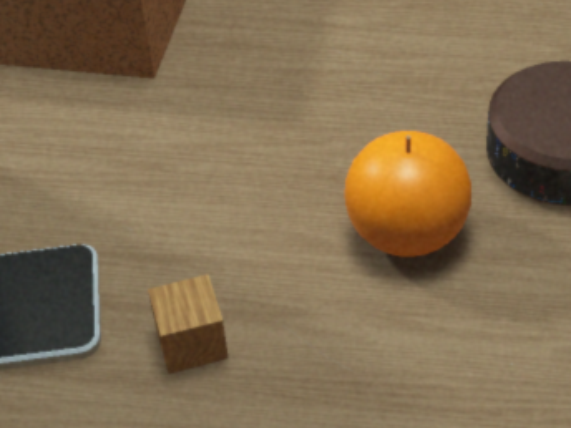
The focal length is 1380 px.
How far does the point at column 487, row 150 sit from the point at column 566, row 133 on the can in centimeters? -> 5.1
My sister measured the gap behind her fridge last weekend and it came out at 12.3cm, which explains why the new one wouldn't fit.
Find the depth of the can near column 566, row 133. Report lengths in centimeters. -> 71.8
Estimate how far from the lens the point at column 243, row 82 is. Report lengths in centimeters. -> 81.4
